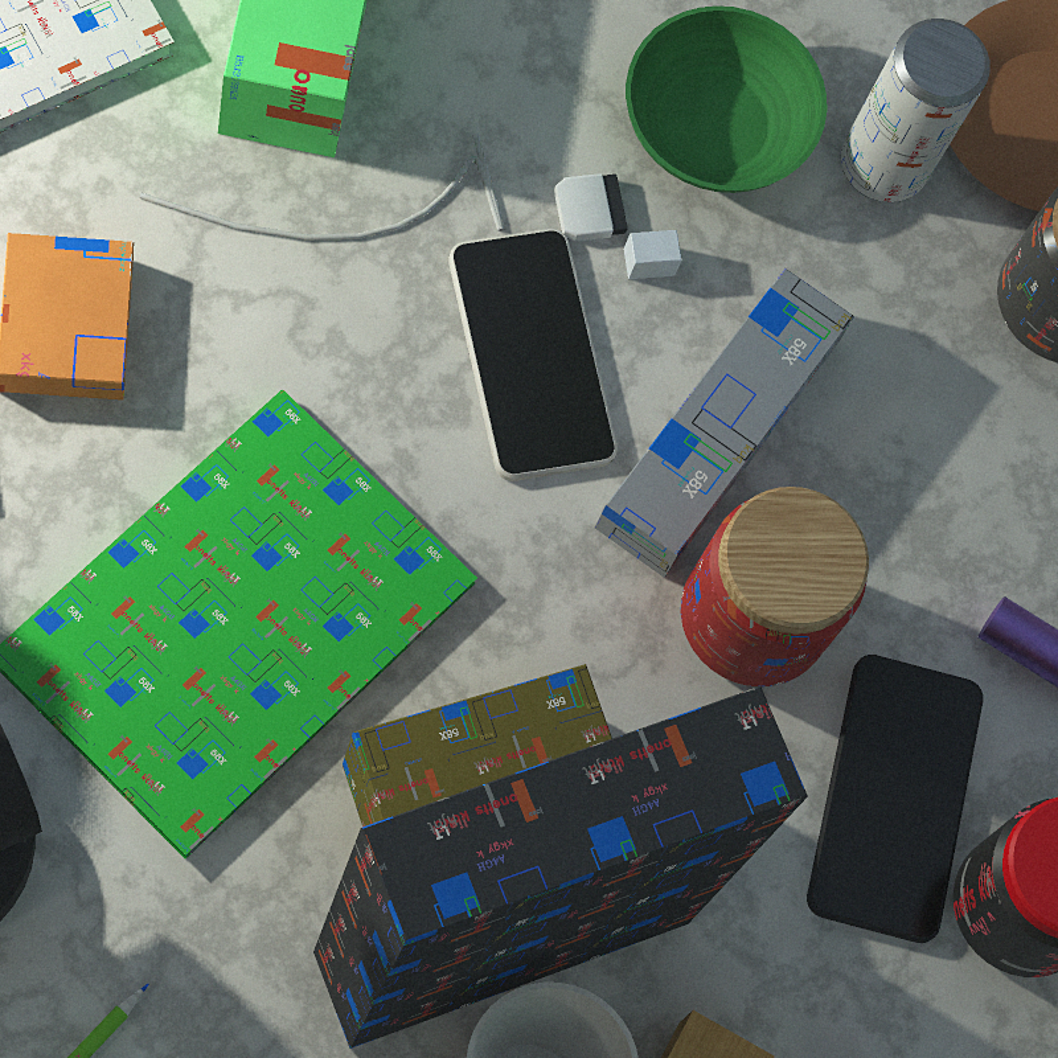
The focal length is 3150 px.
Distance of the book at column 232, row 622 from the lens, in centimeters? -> 171 centimeters
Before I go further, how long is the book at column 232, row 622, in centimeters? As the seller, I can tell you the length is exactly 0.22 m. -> 22 centimeters
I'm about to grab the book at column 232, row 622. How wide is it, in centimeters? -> 15 centimeters
